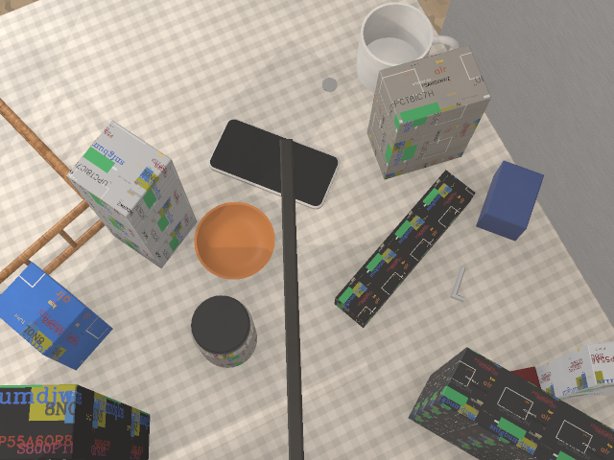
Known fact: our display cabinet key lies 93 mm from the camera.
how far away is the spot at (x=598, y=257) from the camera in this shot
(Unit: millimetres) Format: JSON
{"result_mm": 1516}
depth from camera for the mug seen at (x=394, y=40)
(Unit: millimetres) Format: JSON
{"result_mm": 1038}
